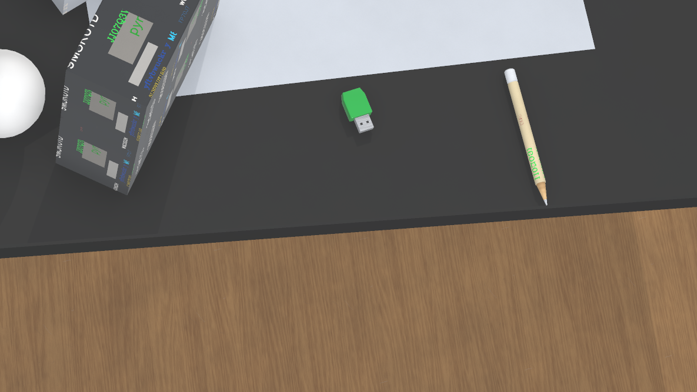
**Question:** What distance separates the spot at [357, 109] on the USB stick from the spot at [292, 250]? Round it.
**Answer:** 0.8 m

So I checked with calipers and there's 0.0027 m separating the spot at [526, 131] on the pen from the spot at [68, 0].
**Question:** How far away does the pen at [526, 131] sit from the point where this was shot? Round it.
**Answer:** 1.6 m

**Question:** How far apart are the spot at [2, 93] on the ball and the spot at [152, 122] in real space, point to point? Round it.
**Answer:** 0.1 m

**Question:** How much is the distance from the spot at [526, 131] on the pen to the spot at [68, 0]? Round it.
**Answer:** Roughly 0.4 m. The 0.0027 m figure must have the wrong number or unit.

